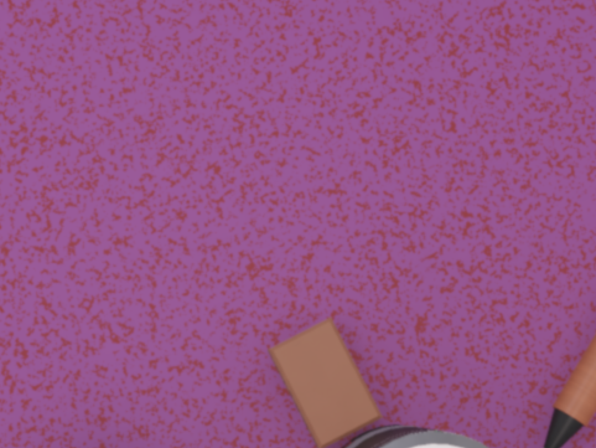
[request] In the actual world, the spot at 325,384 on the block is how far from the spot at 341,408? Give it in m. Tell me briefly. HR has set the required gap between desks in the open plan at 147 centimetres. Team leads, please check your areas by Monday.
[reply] Roughly 0.011 m in a straight line.
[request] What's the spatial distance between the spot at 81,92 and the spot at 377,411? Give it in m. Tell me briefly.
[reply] About 0.173 m.
